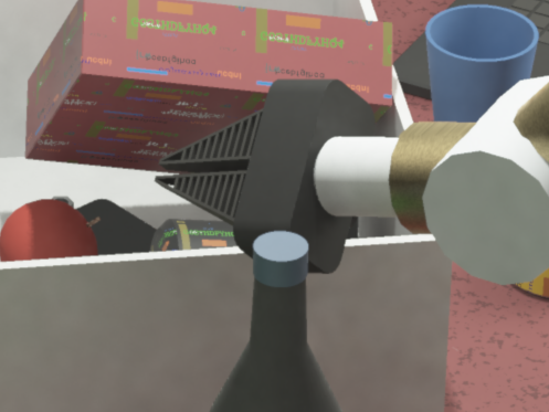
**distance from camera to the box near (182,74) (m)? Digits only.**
2.57

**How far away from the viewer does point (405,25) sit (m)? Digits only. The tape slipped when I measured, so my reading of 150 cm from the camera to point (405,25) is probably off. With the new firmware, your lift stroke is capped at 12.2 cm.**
3.04

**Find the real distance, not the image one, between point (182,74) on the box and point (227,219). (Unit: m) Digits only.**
0.23

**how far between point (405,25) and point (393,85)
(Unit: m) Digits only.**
0.41

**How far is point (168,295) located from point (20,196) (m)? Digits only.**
0.37

